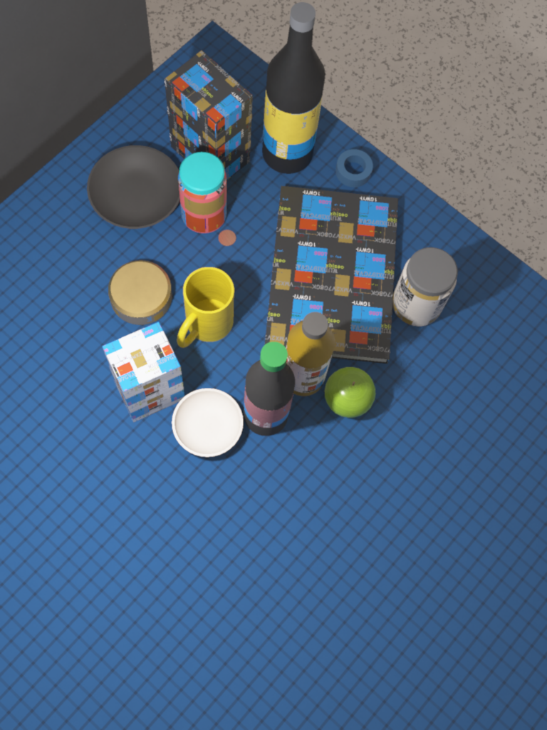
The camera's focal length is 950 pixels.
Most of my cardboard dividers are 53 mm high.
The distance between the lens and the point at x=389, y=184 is 1403 mm.
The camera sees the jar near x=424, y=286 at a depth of 1223 mm.
